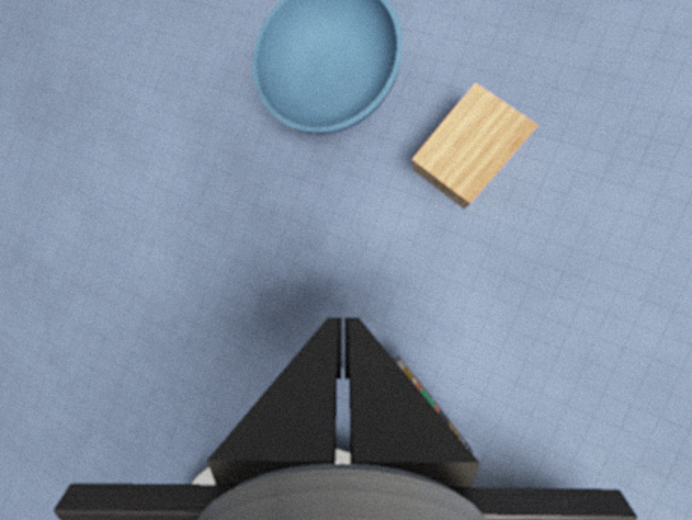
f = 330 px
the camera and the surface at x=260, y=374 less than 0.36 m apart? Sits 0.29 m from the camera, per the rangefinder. Yes
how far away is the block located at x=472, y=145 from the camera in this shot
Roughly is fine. 0.22 m
